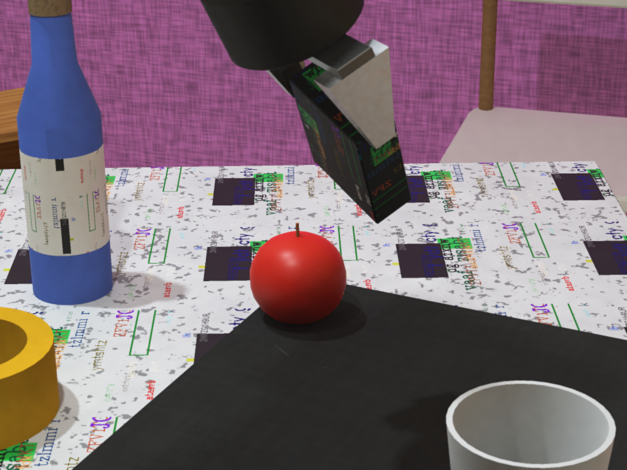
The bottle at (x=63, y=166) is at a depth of 1020 millimetres.
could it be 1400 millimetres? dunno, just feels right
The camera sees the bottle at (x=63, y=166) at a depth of 1020 millimetres.
